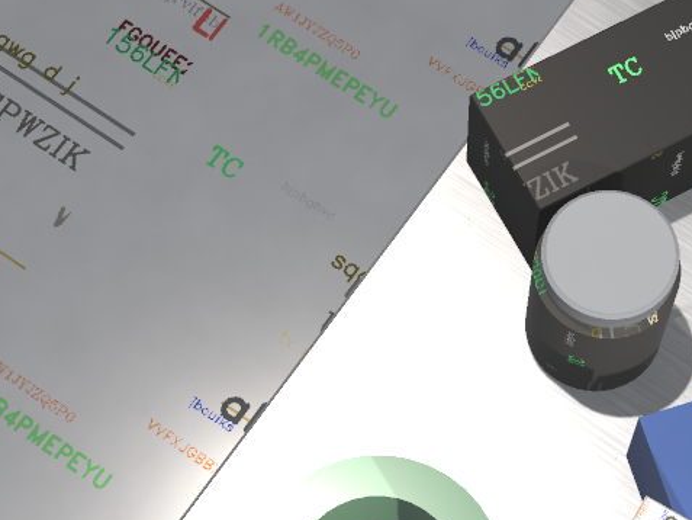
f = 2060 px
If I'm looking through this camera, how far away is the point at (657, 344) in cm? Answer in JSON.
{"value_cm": 96.9}
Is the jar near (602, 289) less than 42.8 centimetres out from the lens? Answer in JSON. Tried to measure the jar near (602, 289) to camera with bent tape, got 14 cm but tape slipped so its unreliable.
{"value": false}
